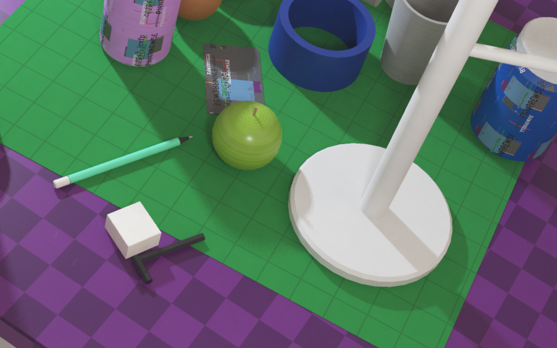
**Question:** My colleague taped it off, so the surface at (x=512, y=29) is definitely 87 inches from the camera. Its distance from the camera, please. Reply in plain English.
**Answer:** Based on your figure, 87 inches.

